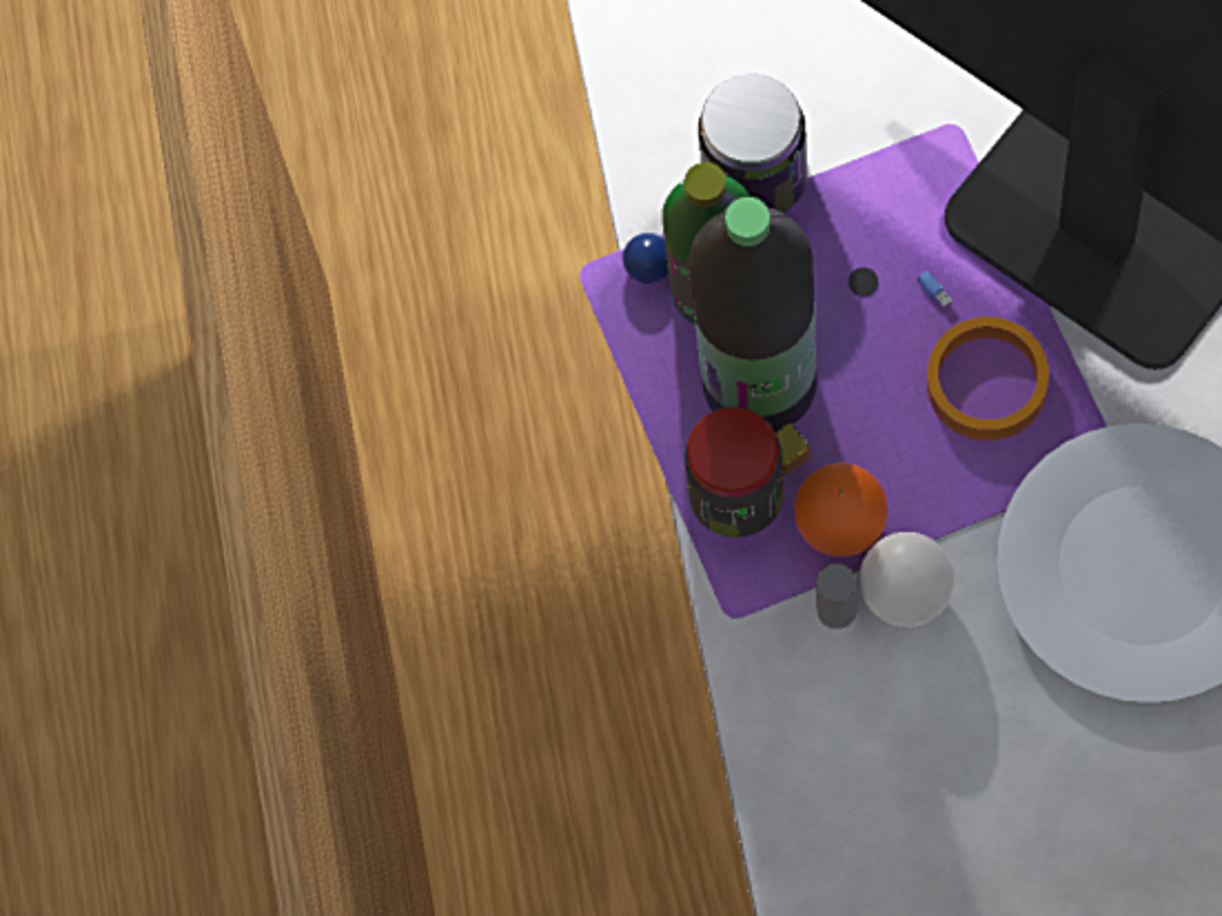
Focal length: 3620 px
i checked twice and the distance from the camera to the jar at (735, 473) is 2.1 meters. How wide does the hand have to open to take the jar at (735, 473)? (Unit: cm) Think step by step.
Depth ≈ 210.0 cm, as given
Endpoints: (686, 475), (781, 468)
Span in the image = √((781 − 686)² + (475 − 468)²) = 95 px
Real span = depth × span in the image ÷ focal length = 210.0 × 95 ÷ 3620 = 5.5 cm
